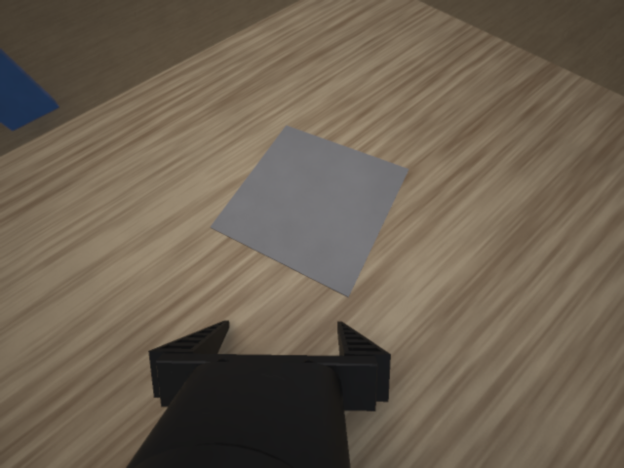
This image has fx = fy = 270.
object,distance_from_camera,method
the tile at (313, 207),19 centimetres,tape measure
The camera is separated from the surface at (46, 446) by 14.1 centimetres.
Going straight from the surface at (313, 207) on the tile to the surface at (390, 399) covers 12.3 centimetres.
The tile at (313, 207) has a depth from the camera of 19 centimetres.
